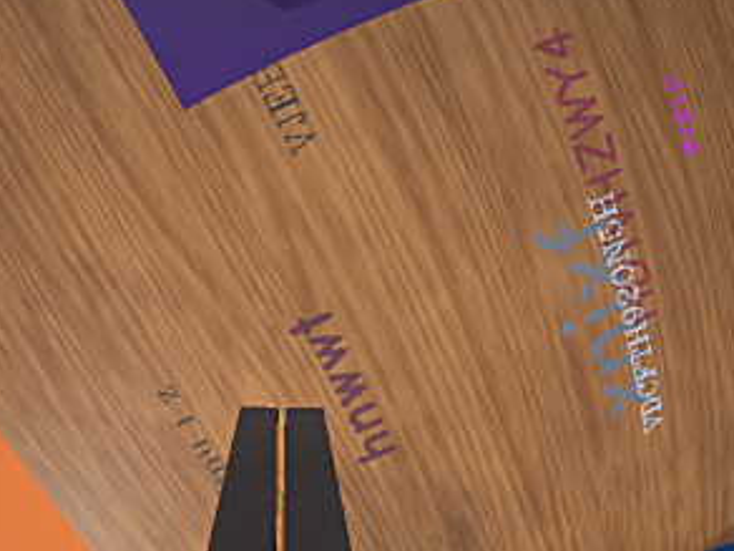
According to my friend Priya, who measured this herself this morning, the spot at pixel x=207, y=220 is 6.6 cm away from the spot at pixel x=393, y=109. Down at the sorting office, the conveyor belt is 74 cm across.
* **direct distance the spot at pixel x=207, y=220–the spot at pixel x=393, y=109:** 6.6 cm.
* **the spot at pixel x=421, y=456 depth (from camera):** 21.5 cm.
